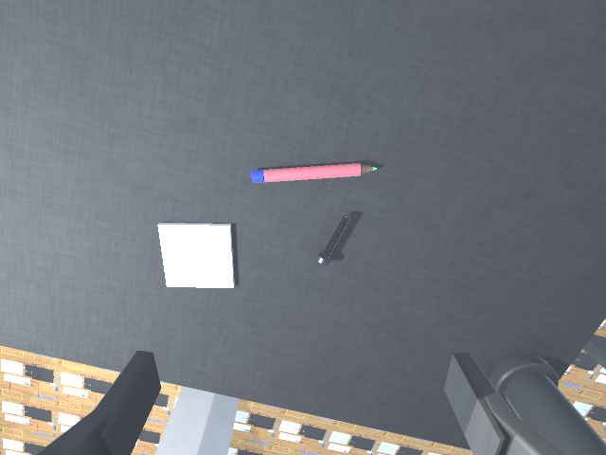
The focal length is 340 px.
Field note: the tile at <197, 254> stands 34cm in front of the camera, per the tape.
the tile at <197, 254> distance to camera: 34cm
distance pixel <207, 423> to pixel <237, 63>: 121cm
